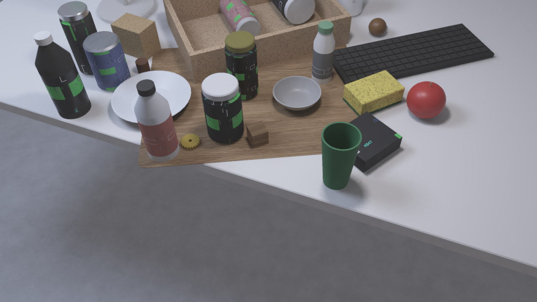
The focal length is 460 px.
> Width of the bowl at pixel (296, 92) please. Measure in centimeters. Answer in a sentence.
The width of the bowl at pixel (296, 92) is 10 centimetres.
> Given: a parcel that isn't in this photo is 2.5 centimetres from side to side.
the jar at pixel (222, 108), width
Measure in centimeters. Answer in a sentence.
The physical width of the jar at pixel (222, 108) comes out to 6.9 centimetres.
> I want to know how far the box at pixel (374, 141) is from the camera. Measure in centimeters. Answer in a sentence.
Measured from the camera, the box at pixel (374, 141) is 84.8 centimetres away.
